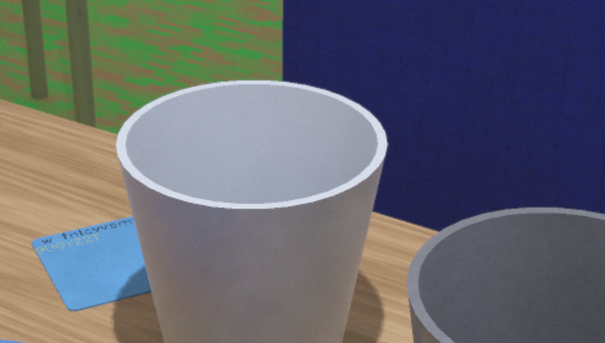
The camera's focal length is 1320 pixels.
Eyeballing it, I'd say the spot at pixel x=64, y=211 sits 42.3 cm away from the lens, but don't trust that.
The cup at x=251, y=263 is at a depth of 40.7 cm.
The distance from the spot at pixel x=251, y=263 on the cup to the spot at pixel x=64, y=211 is 16.8 cm.
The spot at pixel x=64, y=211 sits 55.2 cm from the camera.
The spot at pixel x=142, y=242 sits 43 cm from the camera.
